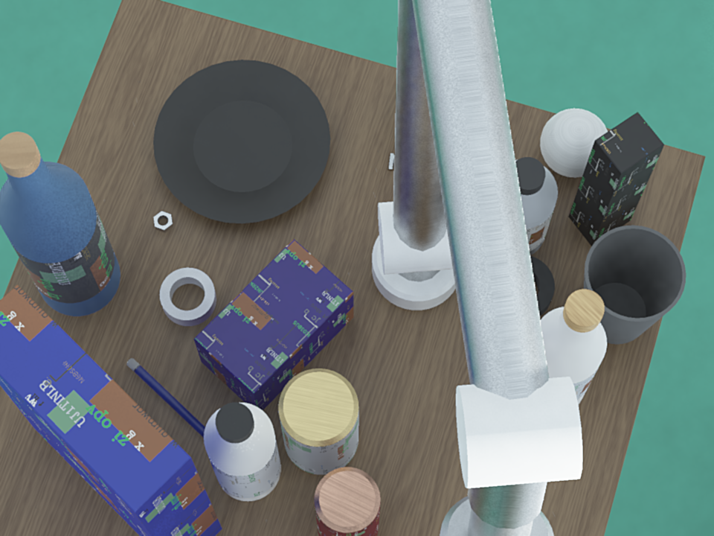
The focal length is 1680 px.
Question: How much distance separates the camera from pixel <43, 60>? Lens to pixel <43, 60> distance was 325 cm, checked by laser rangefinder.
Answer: 325 cm

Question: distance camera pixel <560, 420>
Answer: approximately 128 cm

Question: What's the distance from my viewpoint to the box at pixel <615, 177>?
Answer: approximately 182 cm

